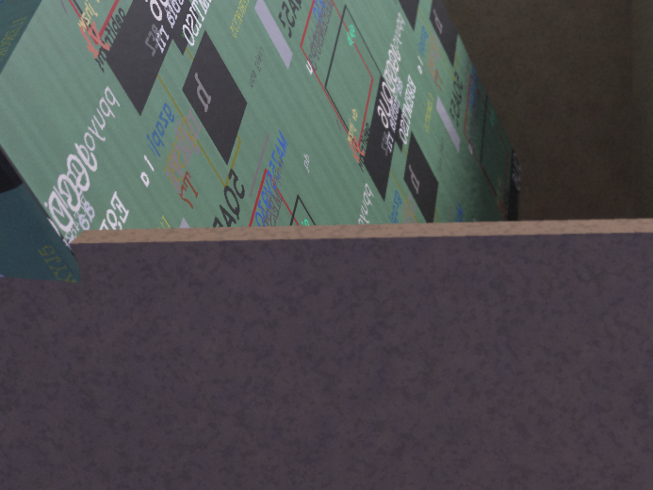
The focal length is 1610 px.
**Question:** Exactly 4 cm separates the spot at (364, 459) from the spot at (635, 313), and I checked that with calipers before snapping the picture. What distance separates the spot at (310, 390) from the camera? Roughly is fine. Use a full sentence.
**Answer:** The depth at the spot at (310, 390) is 21 cm.

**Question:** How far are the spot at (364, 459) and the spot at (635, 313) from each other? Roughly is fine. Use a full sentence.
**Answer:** In the real scene, the spot at (364, 459) and the spot at (635, 313) are separated by 4 cm, point to point.

